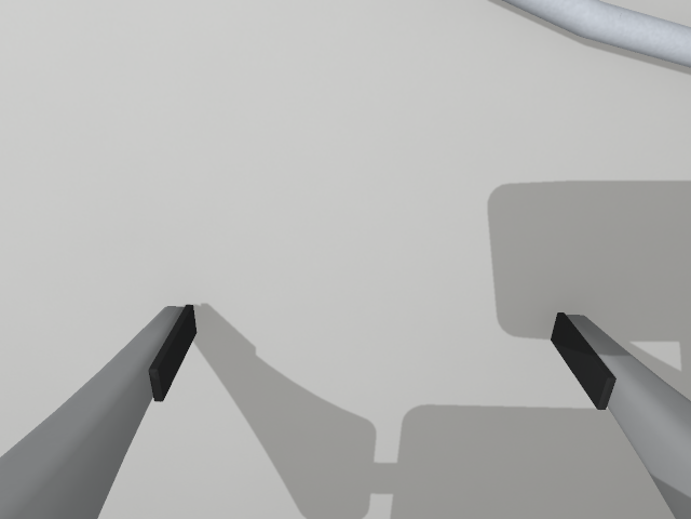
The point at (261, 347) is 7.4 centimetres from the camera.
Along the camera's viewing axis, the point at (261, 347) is 7.4 centimetres out.
